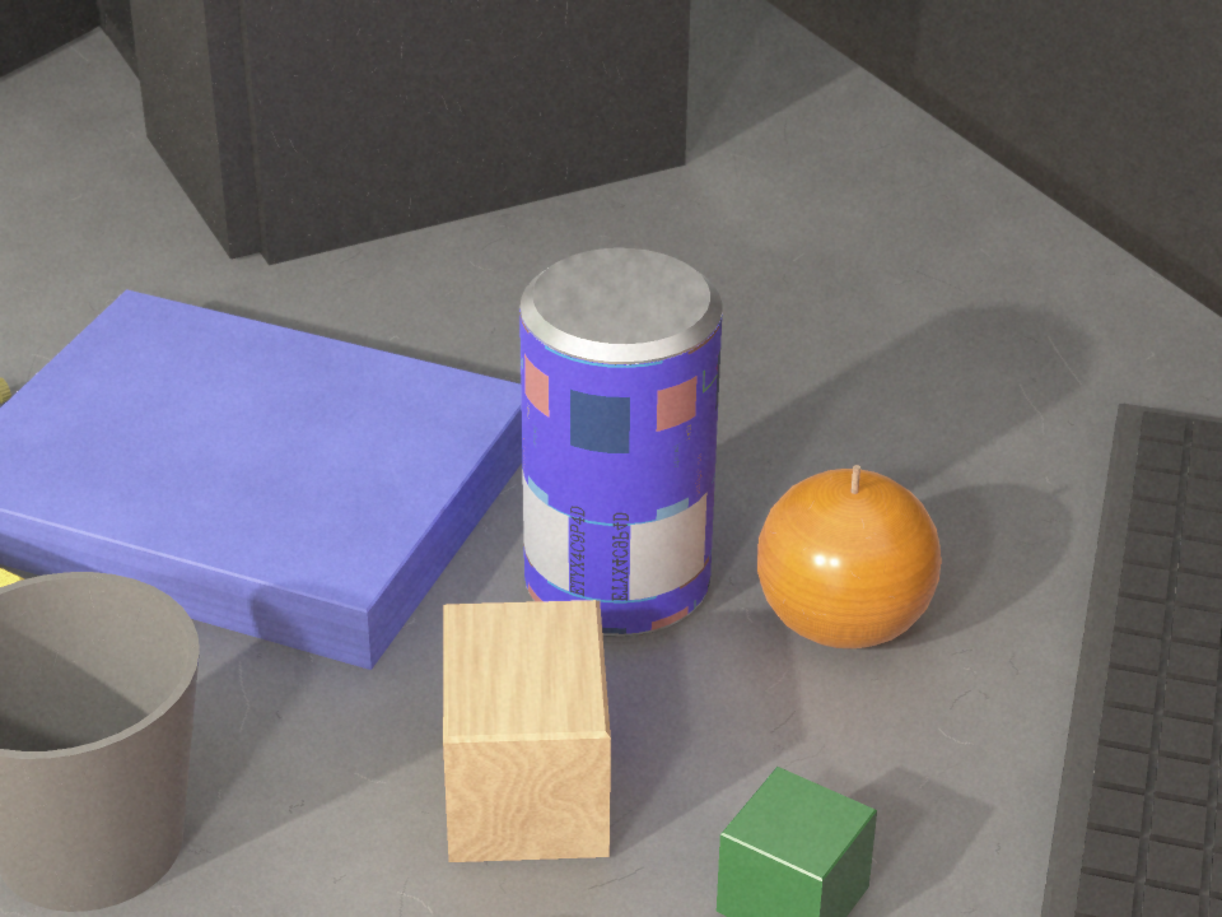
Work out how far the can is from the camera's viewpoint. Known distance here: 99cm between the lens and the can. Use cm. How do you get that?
Distance = 99.0 cm (as stated)
No estimate is needed, so the answer is 99.0 cm.
